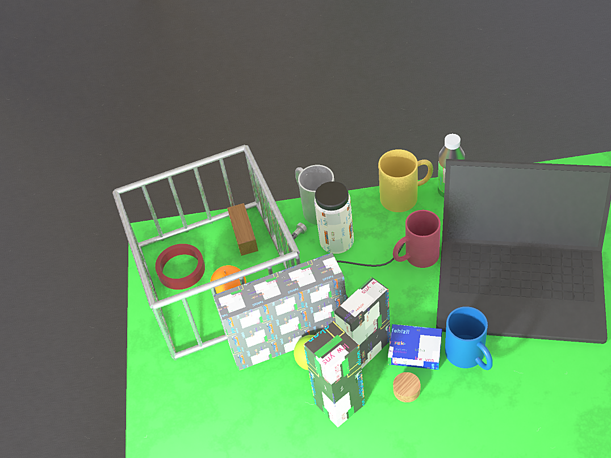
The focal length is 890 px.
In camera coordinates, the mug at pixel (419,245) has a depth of 5.5 ft.
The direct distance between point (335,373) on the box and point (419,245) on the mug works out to 1.2 ft.
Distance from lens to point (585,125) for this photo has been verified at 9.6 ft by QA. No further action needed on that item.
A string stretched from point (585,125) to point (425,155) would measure 1.8 ft.
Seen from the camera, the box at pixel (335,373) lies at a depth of 4.6 ft.
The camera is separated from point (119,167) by 9.9 ft.
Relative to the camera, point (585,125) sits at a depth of 9.6 ft.
